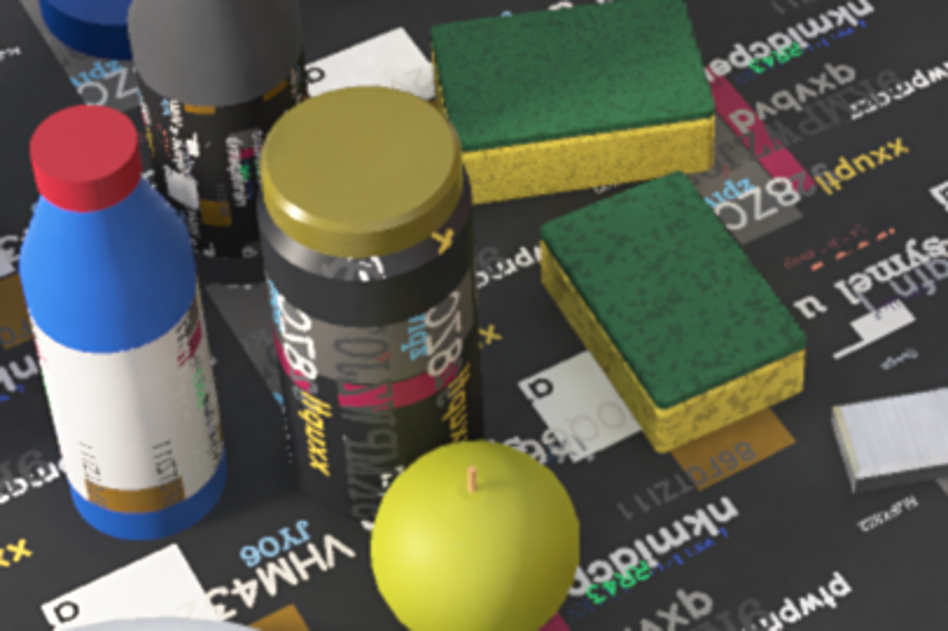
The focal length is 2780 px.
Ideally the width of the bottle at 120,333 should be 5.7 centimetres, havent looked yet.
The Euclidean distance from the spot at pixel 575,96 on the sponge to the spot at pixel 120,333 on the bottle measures 22.1 centimetres.
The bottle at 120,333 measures 4.9 centimetres across.
